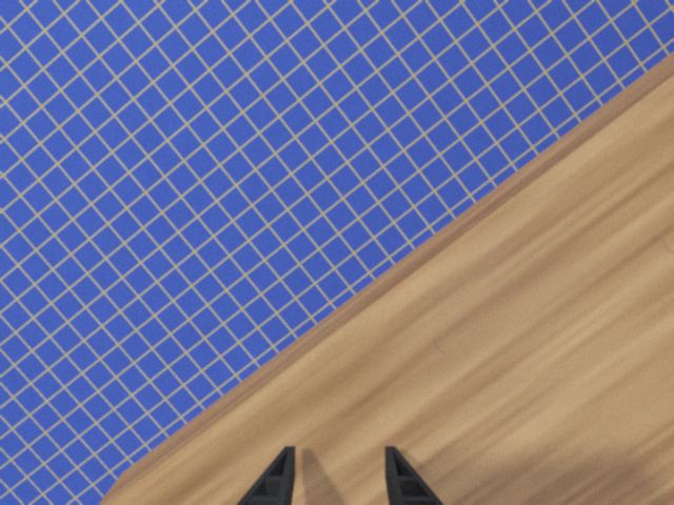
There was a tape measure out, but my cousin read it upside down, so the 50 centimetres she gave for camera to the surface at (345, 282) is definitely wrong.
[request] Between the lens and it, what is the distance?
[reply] 82 centimetres.
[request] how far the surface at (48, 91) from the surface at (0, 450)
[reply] 61.4 centimetres.
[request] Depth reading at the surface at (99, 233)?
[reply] 81.3 centimetres.
